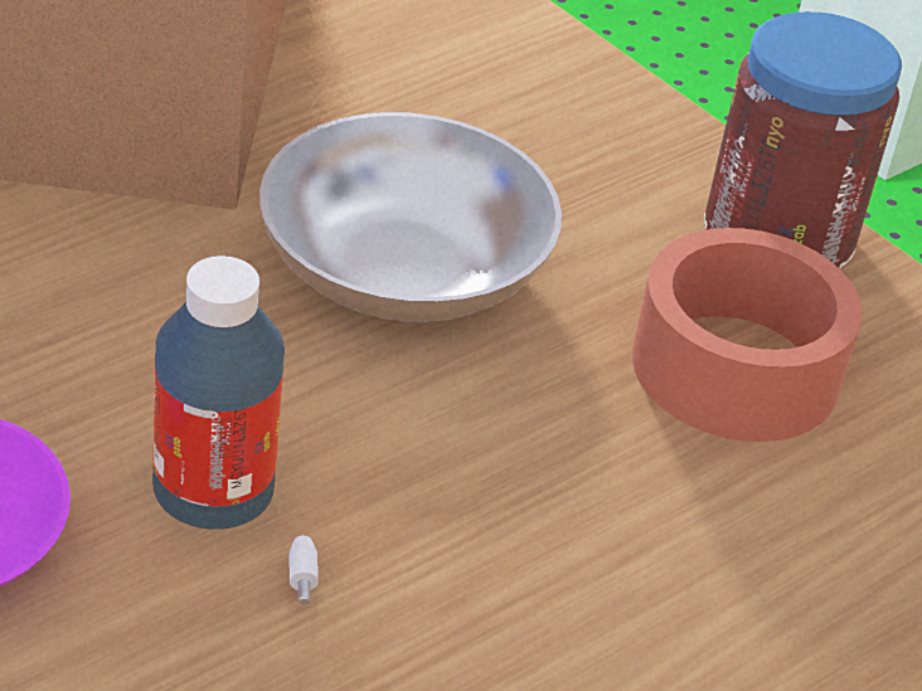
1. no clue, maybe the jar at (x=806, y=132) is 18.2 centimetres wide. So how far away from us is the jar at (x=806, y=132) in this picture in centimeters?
98.5
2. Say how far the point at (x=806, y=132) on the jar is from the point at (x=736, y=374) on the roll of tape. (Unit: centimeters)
13.2
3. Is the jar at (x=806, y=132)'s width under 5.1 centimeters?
no
